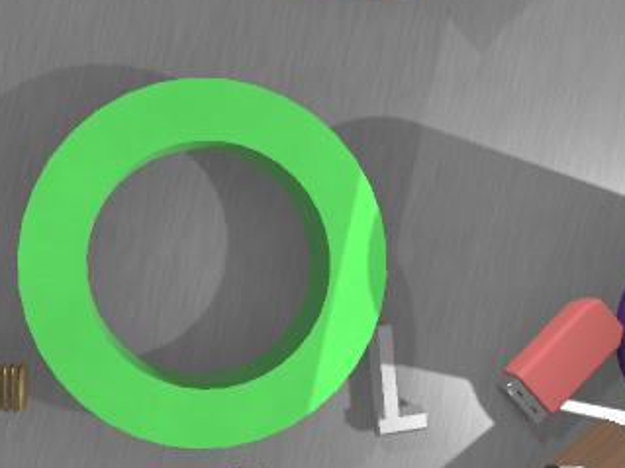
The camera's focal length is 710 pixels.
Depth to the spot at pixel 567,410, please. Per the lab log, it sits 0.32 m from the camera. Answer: 0.32 m
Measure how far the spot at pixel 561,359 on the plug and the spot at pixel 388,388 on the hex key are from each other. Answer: roughly 0.074 m
